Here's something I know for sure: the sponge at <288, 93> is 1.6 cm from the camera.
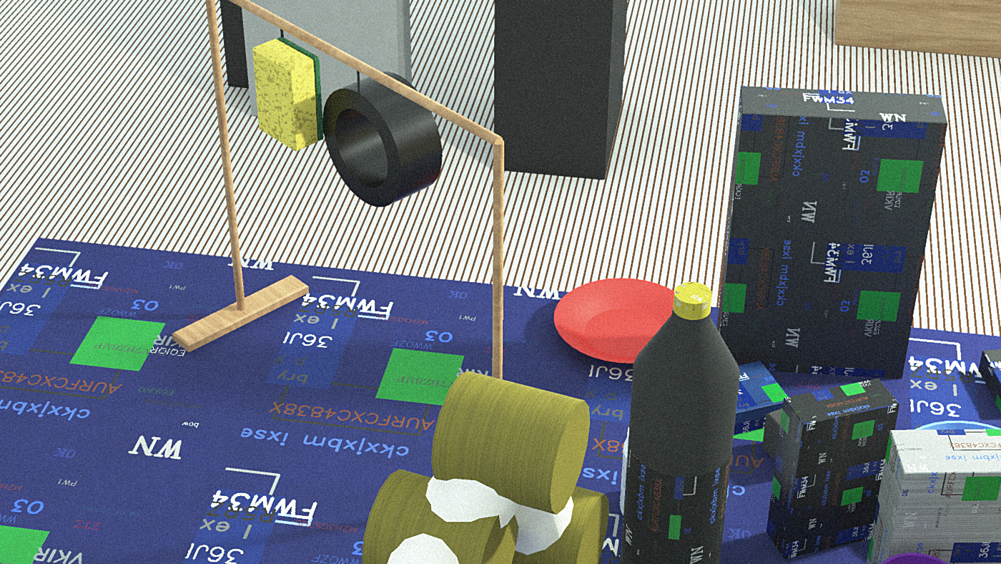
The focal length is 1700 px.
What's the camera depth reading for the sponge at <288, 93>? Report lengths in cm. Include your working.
1.6 cm can't be right, so I'll go by the picture.
Physical size ~ 10.1 cm
Opposite edges: (284, 38), (293, 149)
Apparent size = sqrt((293 - 284)**2 + (149 - 38)**2) = 111 px
Depth = focal length * physical size / apparent size = 1700 * 10.1 / 111 = 154.7 cm
